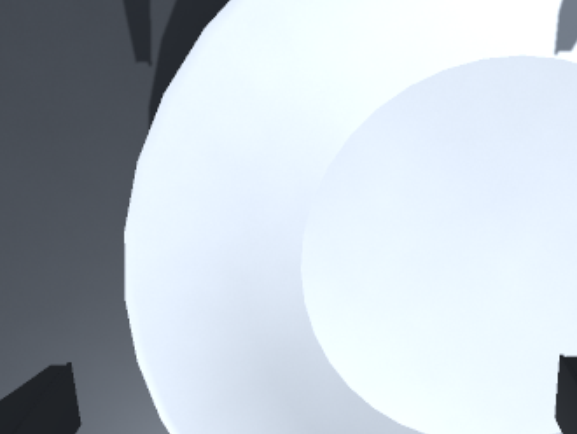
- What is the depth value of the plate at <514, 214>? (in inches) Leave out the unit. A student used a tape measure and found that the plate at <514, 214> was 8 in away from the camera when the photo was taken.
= 8
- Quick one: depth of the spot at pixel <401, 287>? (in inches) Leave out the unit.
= 8.3
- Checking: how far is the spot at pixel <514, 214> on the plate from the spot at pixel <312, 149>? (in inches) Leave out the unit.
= 2.5
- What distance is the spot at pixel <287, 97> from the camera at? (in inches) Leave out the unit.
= 7.4
